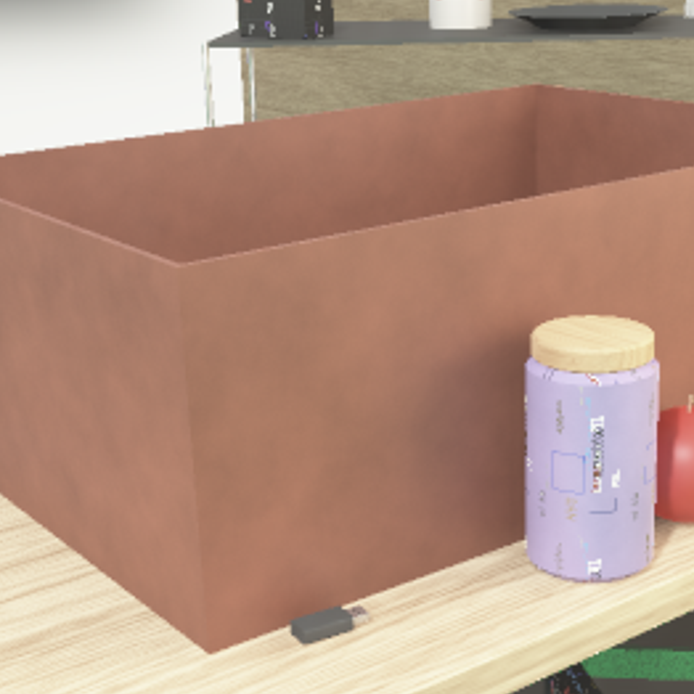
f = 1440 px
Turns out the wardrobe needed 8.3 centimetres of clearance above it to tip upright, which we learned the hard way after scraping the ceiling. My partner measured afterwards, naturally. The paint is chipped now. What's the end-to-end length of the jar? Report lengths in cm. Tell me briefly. Probably 15.7 centimetres.
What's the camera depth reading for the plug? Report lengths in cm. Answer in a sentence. The depth is 80.8 centimetres.
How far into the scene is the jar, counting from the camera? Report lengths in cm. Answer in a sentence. The camera is 83 centimetres from the jar.
